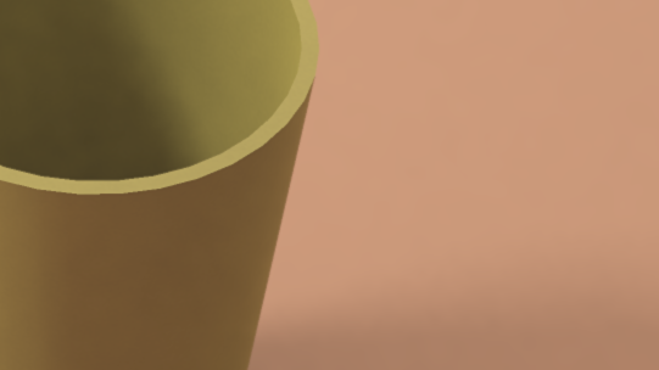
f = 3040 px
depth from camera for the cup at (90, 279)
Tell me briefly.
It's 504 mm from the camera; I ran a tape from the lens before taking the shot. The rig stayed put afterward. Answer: 504 mm, going by the figure you gave.
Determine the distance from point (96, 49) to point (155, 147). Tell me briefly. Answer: I get 24 mm.
